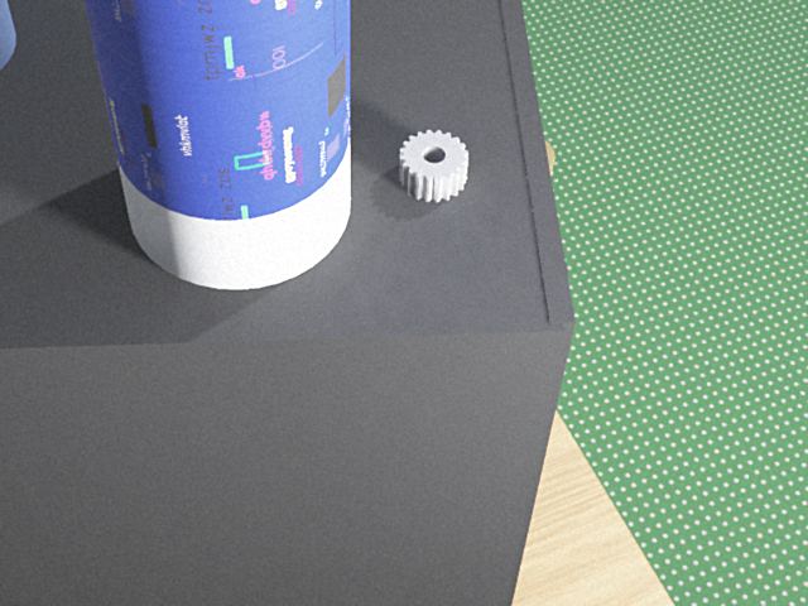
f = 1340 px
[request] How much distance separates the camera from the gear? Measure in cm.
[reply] 53.4 cm
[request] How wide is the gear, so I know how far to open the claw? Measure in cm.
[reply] 2.7 cm
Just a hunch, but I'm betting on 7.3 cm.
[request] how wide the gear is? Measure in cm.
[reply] 2.7 cm
